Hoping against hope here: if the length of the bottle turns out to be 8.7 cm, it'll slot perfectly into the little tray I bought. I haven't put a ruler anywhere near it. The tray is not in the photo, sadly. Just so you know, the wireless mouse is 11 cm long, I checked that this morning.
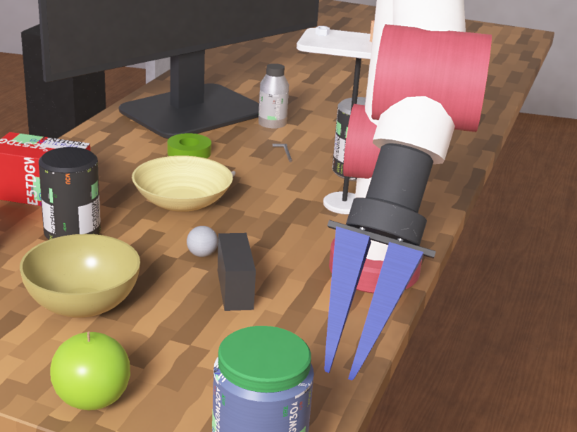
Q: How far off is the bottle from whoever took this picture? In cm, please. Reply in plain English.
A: Maybe 153.9 cm.
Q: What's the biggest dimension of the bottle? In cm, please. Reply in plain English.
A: close to 10.7 cm
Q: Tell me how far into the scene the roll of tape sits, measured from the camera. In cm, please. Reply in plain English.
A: Approximately 144 cm.
